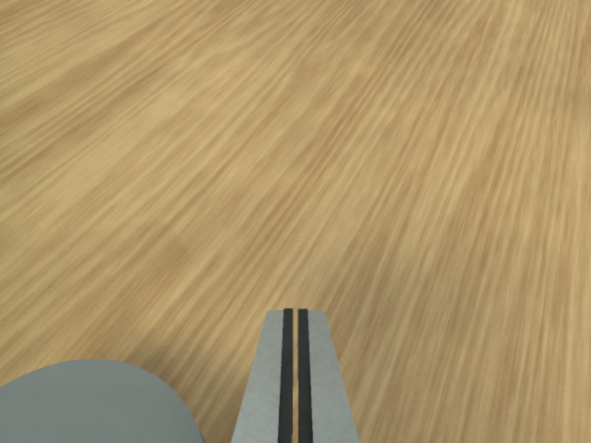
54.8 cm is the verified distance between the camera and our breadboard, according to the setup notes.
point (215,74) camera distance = 18.8 cm
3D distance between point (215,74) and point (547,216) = 14.8 cm
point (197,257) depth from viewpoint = 12.9 cm
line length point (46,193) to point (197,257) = 5.8 cm
